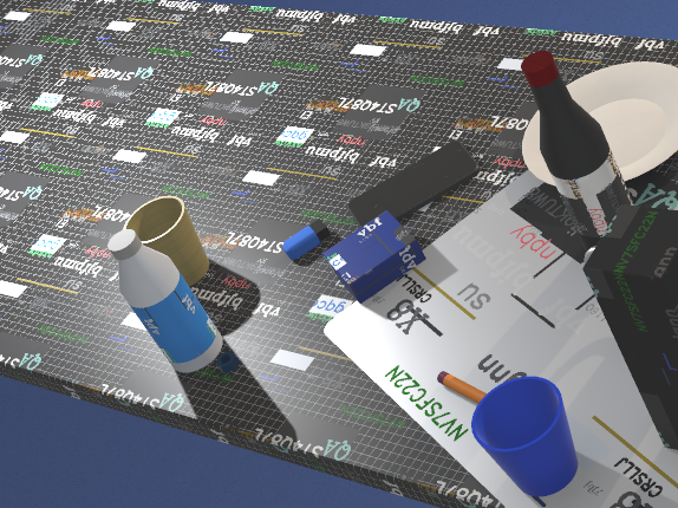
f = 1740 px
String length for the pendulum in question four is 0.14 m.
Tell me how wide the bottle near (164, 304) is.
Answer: 0.06 m.
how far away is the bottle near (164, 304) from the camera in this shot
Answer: 1.72 m.
